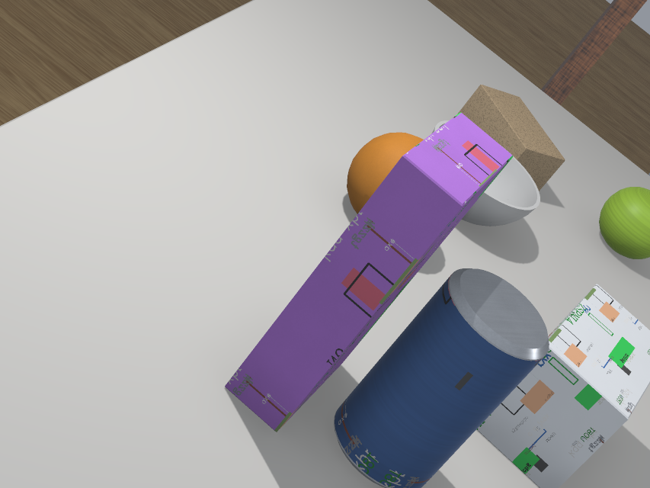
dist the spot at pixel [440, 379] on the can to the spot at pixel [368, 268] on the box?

~76 mm.

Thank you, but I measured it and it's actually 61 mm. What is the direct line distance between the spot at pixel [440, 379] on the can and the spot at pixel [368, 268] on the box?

61 mm.

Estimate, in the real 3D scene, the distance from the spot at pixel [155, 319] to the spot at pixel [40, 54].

~1487 mm.

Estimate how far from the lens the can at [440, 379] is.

~556 mm.

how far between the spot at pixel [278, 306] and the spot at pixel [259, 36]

~283 mm.

